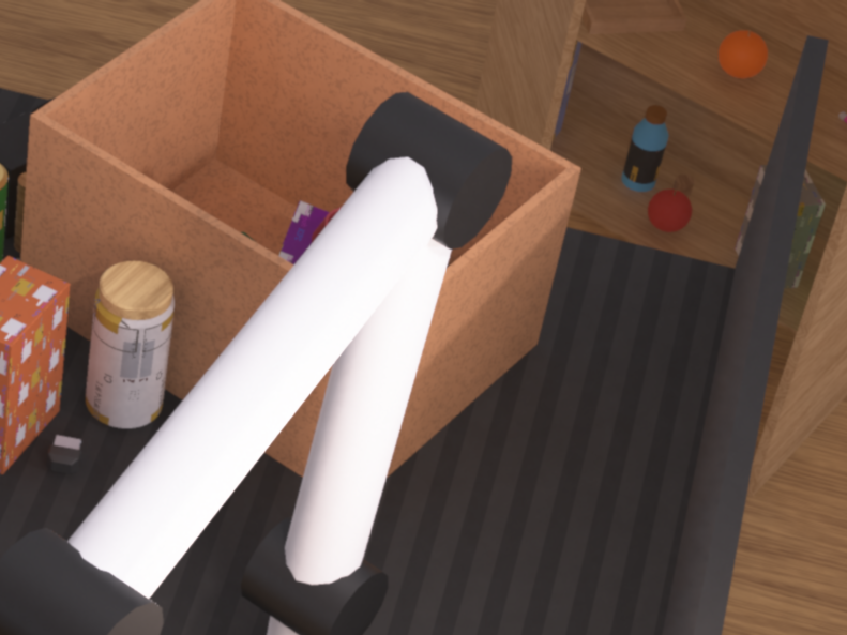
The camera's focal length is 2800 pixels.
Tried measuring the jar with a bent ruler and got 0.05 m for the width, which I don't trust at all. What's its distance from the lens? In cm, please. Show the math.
Physical span ≈ 6.9 cm
Edges: (91, 341), (168, 348)
Apparent span = √((168 − 91)² + (348 − 341)²) = 77 px
Depth = focal length × physical span / apparent span = 2800 × 6.9 / 77 = 250.9 cm
